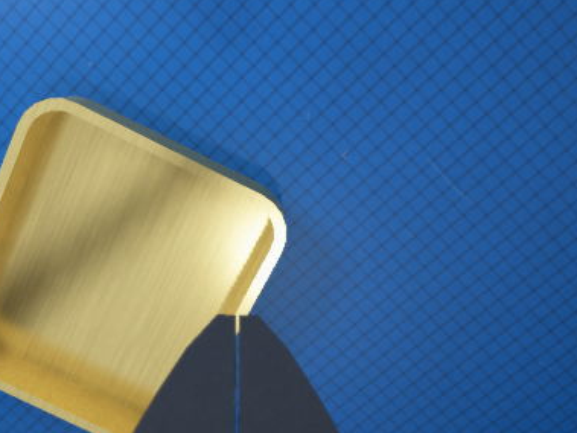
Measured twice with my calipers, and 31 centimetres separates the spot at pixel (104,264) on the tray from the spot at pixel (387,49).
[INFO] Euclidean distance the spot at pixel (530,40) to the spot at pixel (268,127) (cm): 22
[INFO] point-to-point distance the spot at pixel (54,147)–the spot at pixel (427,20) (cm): 33
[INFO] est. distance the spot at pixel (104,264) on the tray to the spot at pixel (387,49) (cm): 31
